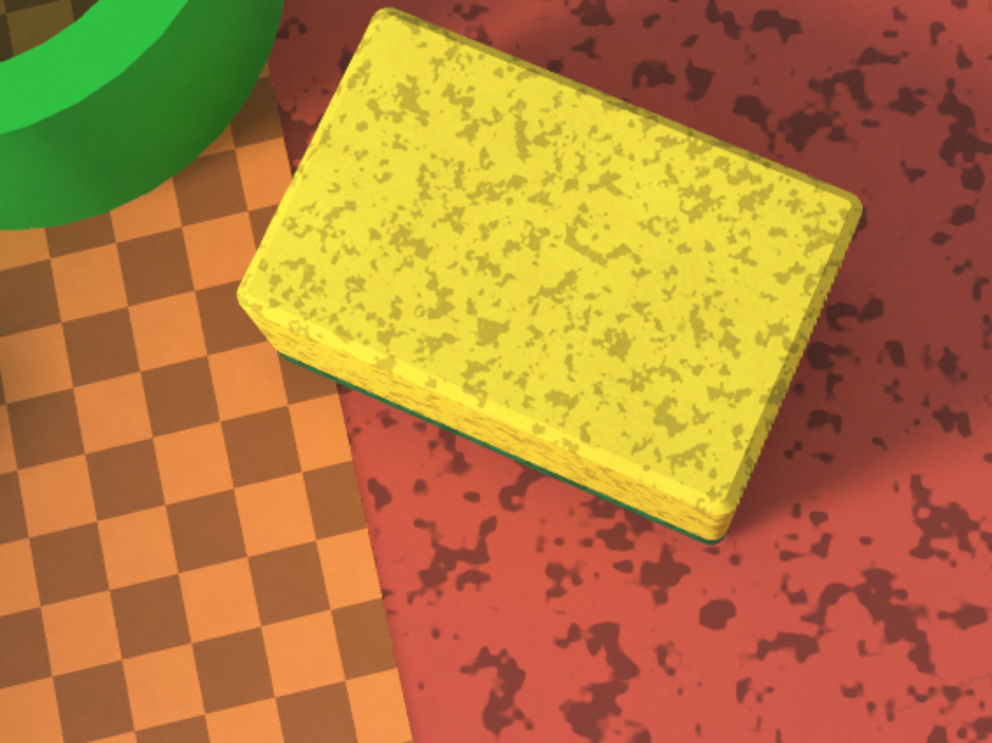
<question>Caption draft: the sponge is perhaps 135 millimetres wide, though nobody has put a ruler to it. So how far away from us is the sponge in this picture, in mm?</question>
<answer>308</answer>
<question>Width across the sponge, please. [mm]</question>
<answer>87</answer>
